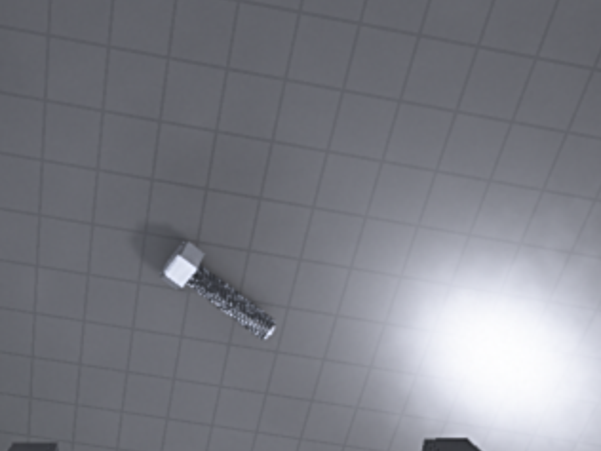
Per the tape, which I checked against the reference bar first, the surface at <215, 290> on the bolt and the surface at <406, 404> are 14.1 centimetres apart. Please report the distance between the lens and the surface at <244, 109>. 25.1 centimetres
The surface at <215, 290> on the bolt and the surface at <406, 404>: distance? 14.1 centimetres
